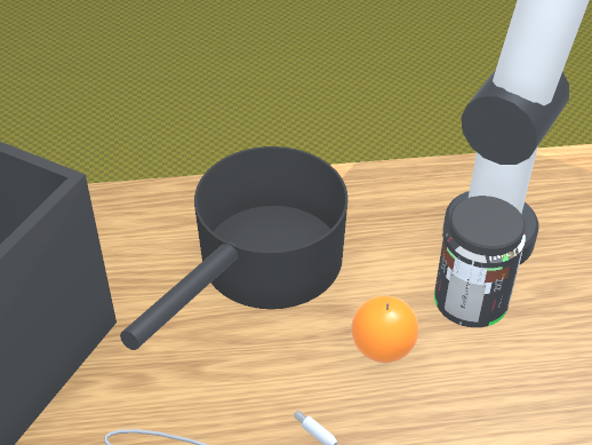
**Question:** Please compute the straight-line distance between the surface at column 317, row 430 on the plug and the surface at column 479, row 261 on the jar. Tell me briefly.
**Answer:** roughly 9.3 inches

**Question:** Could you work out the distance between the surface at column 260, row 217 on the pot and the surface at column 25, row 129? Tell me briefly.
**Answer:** Roughly 63.3 inches in a straight line.

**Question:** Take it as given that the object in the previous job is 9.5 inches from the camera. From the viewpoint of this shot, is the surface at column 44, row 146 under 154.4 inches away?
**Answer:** Yes

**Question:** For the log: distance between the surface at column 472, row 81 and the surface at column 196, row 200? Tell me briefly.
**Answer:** Just about 72.9 inches.

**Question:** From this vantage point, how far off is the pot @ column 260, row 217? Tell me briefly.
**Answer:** 45.8 inches, roughly.

